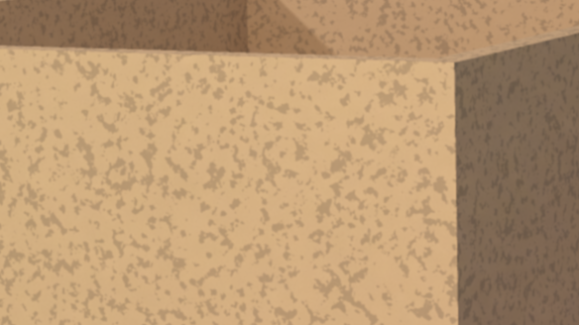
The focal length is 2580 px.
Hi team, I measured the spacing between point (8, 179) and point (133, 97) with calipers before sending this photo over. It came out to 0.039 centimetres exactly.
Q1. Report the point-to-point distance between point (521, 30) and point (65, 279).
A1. Approximately 39.3 centimetres.

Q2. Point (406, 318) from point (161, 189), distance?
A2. Approximately 9.5 centimetres.

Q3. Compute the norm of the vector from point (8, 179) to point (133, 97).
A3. It looks closer to 5.9 centimetres, so I'd double-check that 0.039 centimetres.

